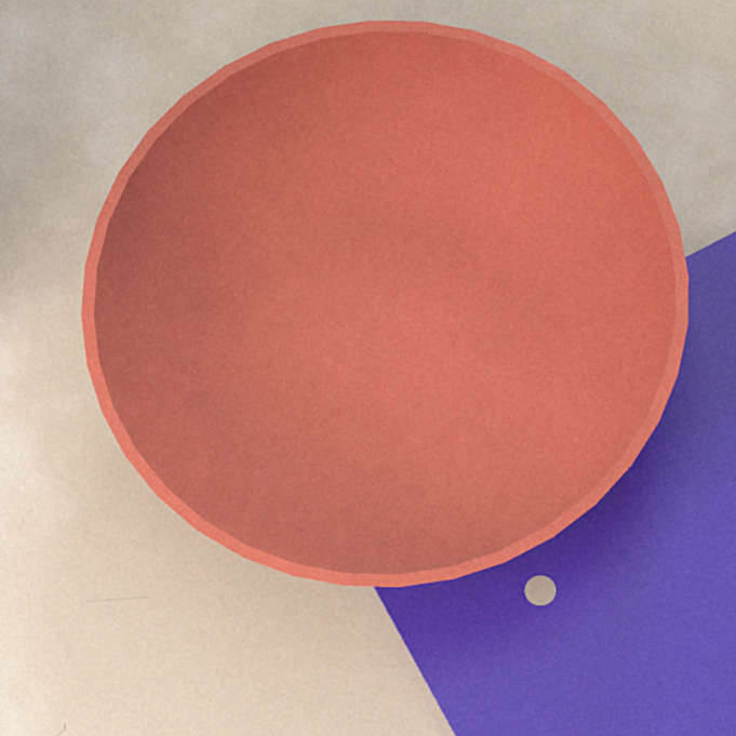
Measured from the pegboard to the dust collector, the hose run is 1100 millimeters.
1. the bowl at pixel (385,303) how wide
144 millimeters
